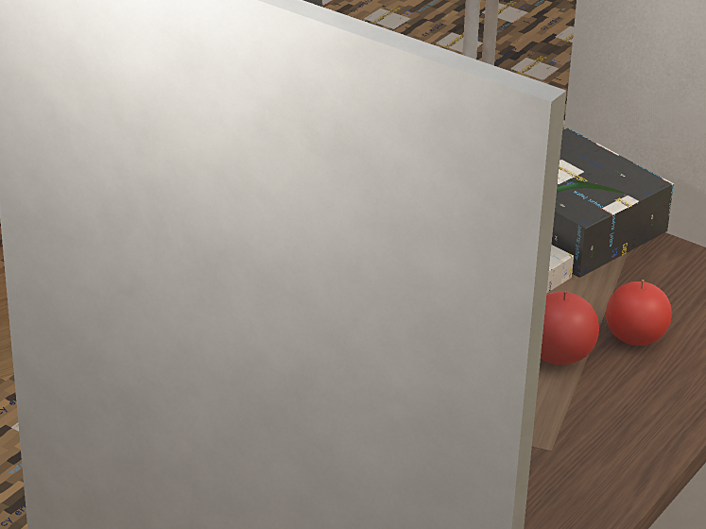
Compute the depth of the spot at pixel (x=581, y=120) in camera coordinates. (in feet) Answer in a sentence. The depth of the spot at pixel (x=581, y=120) is 8.5 feet.
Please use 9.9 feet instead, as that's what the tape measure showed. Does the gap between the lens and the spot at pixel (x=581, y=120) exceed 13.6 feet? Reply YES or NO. NO
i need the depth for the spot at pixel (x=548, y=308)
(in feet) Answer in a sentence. The depth of the spot at pixel (x=548, y=308) is 7.4 feet.
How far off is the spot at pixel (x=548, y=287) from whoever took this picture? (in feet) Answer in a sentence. The camera sees the spot at pixel (x=548, y=287) at a depth of 8 feet.
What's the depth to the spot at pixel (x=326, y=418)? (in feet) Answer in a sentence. In camera coordinates, the spot at pixel (x=326, y=418) has a depth of 5.9 feet.
